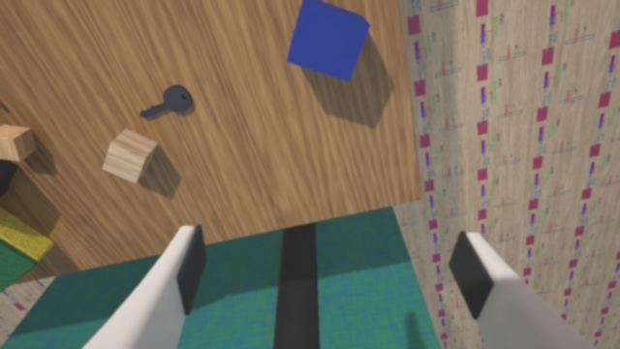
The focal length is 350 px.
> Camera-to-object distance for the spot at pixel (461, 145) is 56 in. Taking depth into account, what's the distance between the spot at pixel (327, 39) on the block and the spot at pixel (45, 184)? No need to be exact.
15 in.
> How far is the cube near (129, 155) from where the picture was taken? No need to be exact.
14 in.
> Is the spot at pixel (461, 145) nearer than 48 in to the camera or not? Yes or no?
No.
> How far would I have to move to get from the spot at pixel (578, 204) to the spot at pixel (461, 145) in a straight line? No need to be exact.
26 in.
